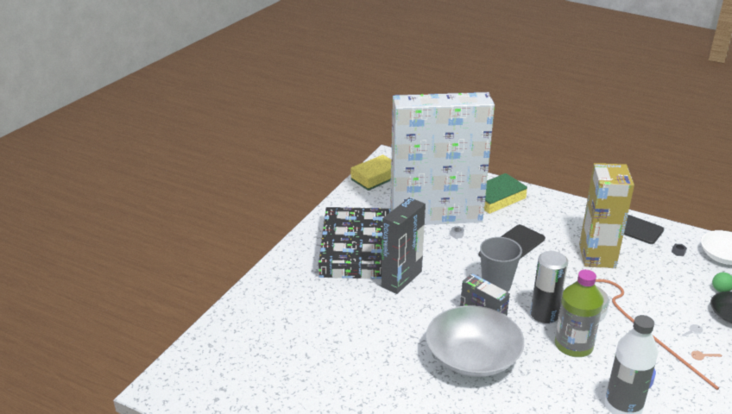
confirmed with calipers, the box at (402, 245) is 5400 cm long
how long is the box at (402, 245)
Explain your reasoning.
5400 cm can't be right, so I'll go by the picture.
Distance: about 159.4 cm
Endpoints: (400, 291), (404, 201)
Span in pixels = sqrt((404 - 400)^2 + (291 - 201)^2) = 90 px
Focal length: about 840 px
Actual span = distance * span in pixels / focal length = 159.4 * 90 / 840 = 17.1 cm
